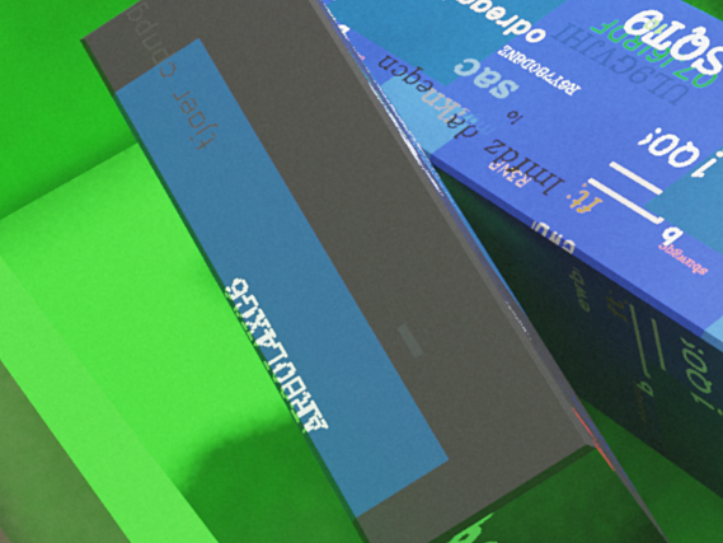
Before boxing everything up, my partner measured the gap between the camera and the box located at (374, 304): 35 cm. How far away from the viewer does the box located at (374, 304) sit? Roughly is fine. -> Depth: 35 cm.
